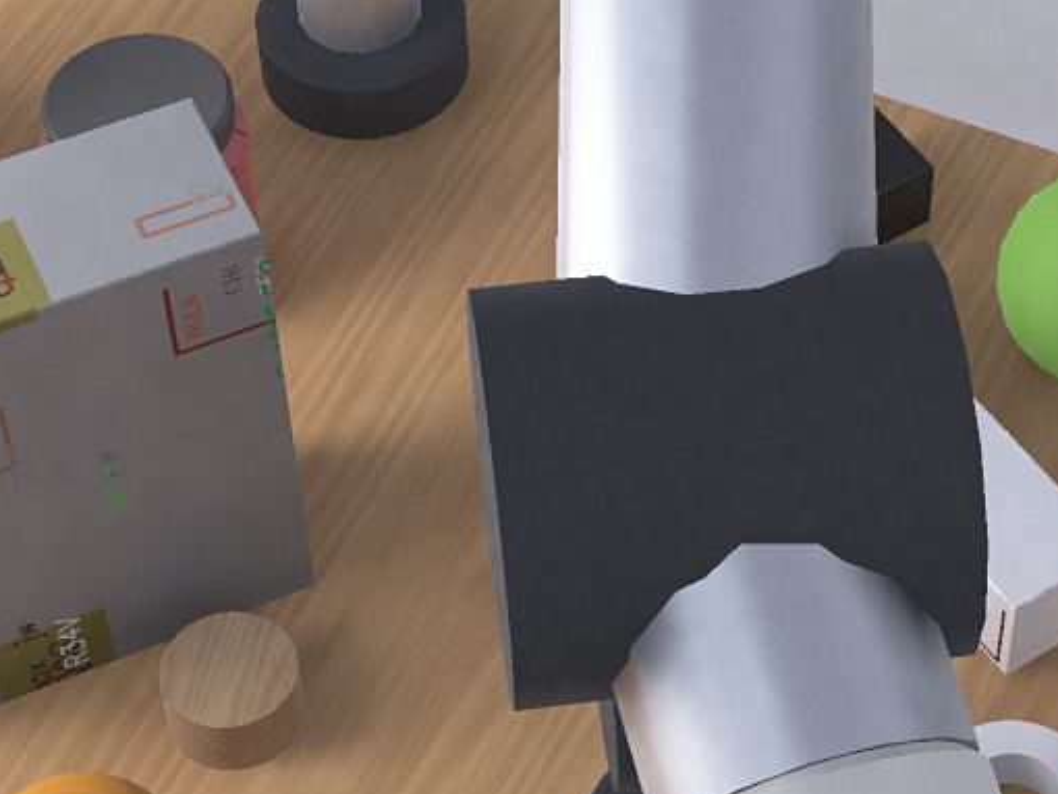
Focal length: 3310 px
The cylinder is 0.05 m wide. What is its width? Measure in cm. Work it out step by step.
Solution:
Real size ~ 5.0 cm, as given
No estimate is needed, so the answer is 5.0 cm.
